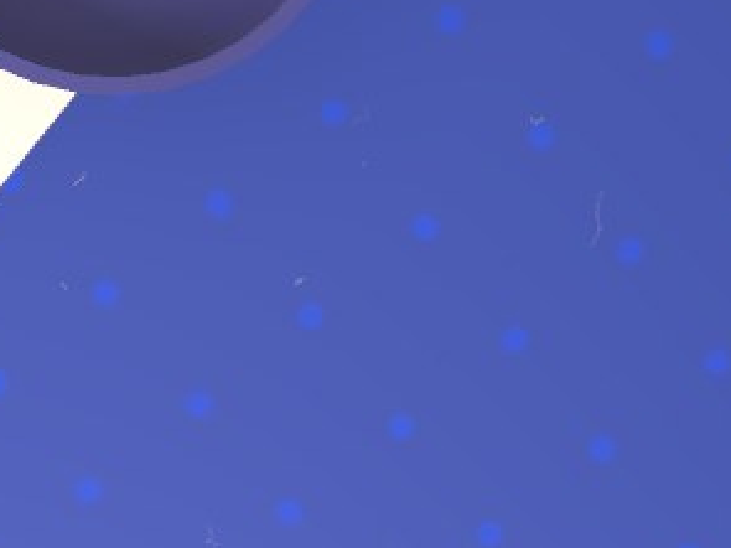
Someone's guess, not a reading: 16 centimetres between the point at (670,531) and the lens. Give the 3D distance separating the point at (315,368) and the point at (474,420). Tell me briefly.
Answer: Measured point to point, the point at (315,368) and the point at (474,420) are 3.2 centimetres apart.
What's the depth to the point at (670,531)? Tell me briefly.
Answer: The point at (670,531) has a depth from the camera of 23.8 centimetres.
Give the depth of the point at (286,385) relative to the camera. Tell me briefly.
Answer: The camera is separated from the point at (286,385) by 23.4 centimetres.
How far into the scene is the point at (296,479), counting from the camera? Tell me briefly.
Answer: The depth of the point at (296,479) is 23.8 centimetres.
